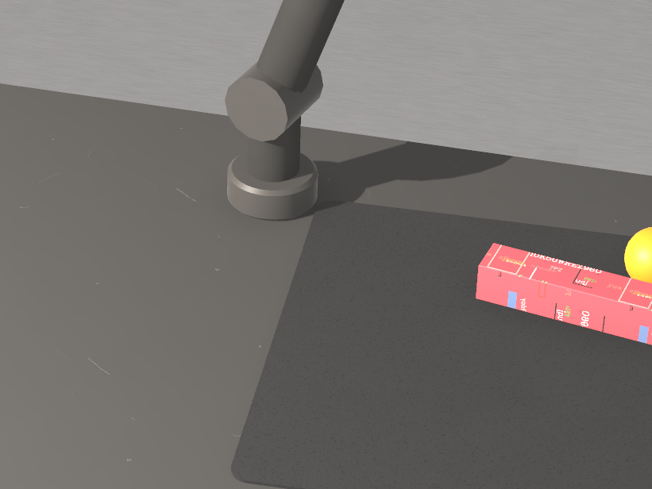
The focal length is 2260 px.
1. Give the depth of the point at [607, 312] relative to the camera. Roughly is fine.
approx. 2m
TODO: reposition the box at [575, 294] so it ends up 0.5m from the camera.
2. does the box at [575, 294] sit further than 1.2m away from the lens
yes
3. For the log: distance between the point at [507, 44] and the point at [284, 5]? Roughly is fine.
approx. 2.1m
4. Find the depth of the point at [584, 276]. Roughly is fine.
approx. 2.1m
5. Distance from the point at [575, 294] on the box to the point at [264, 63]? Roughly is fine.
approx. 0.4m
